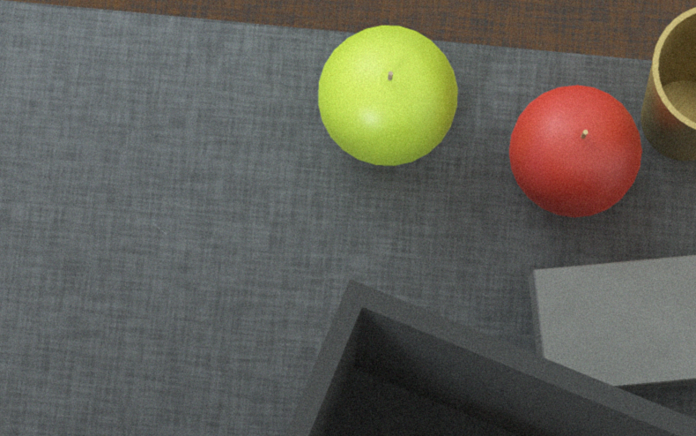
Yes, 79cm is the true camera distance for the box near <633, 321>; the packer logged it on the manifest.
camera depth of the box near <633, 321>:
79cm
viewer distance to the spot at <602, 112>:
78cm
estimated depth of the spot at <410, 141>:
78cm
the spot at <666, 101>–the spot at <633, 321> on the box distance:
9cm
